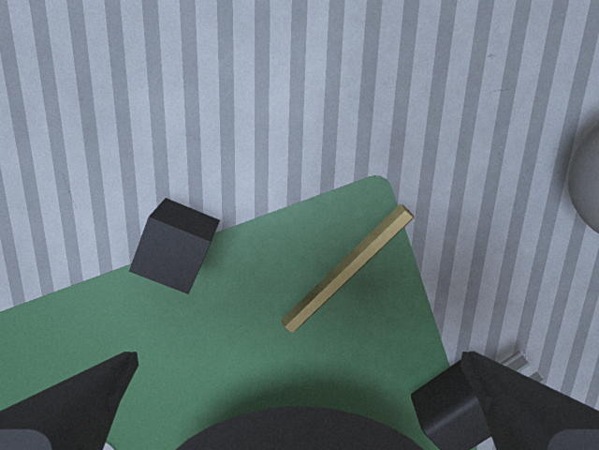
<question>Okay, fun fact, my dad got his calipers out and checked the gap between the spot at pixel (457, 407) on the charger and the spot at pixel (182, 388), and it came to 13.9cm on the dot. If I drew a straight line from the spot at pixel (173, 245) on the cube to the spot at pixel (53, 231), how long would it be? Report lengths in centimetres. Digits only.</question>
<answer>6.8</answer>
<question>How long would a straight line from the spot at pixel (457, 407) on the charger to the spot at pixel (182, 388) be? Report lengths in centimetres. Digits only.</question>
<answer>13.9</answer>
